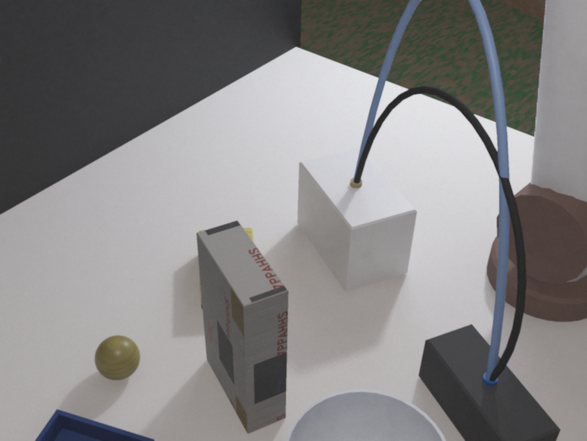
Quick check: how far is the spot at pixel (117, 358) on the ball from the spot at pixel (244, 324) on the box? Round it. 17 cm
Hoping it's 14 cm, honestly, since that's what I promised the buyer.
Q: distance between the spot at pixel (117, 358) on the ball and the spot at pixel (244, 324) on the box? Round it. 17 cm
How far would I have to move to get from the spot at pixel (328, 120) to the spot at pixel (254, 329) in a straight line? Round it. 56 cm
